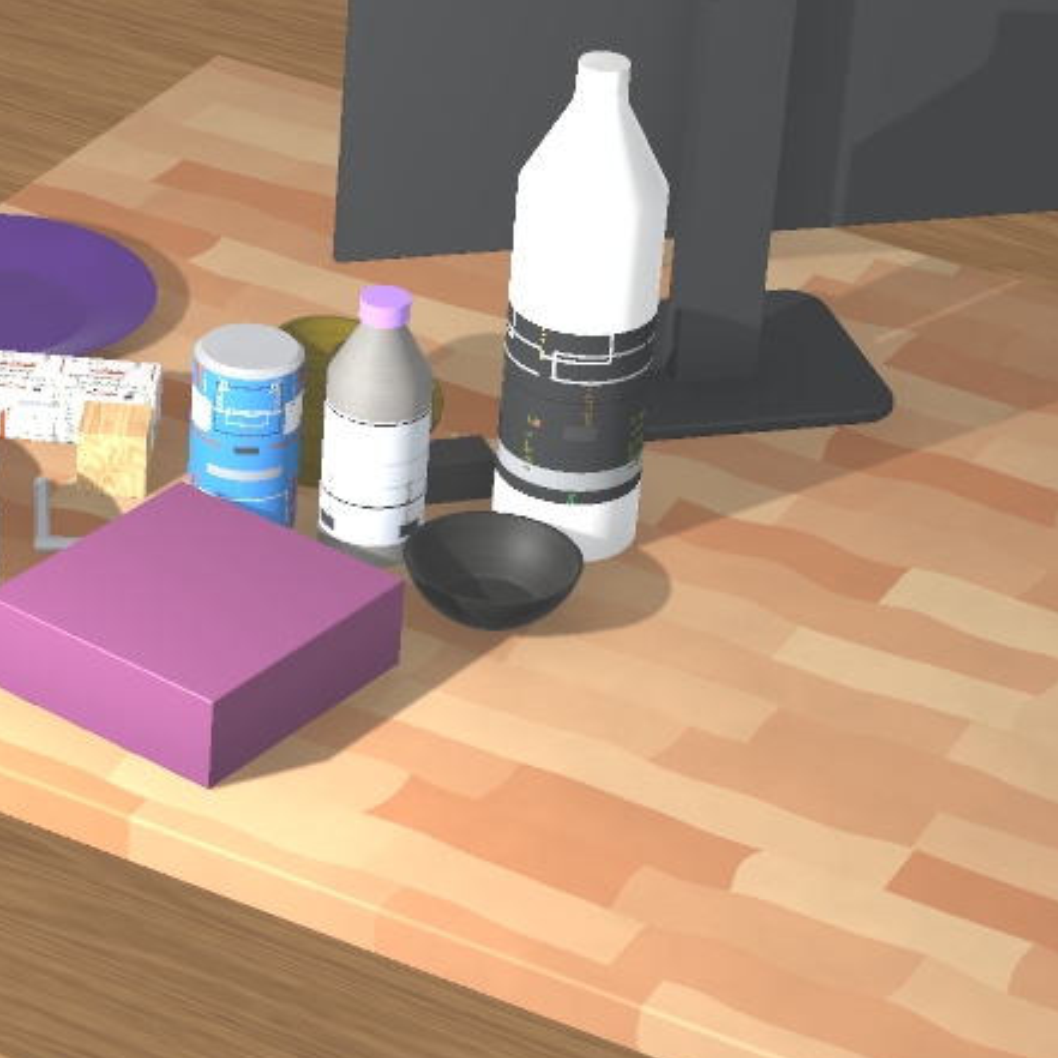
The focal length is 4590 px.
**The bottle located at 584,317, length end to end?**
0.3 metres

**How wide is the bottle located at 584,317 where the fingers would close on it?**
0.09 metres

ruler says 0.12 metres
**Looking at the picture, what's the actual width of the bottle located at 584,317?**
0.12 metres

